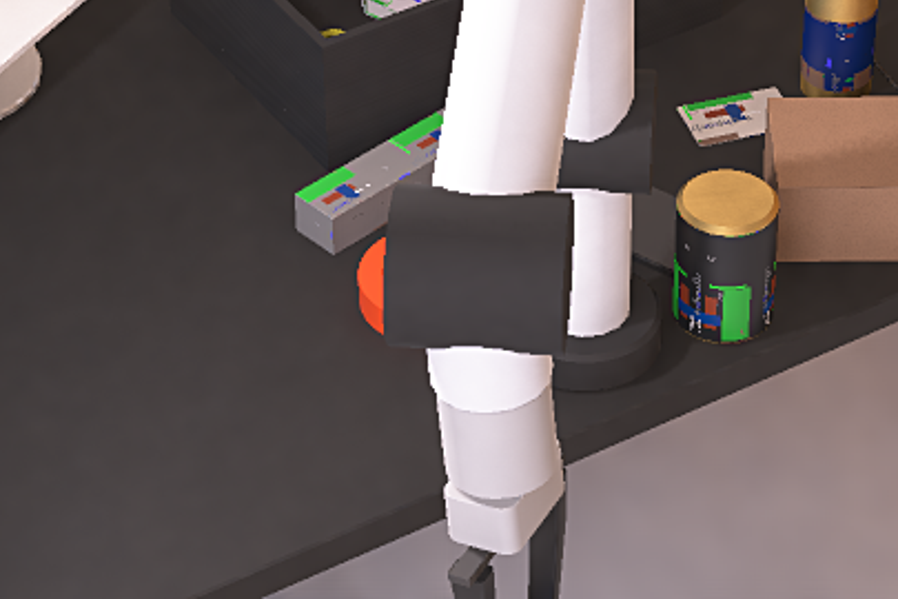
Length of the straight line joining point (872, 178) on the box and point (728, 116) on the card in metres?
about 0.21 m
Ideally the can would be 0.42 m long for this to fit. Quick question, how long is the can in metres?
about 0.13 m
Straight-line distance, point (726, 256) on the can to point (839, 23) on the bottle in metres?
about 0.31 m
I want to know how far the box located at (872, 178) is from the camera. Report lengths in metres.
about 2.37 m
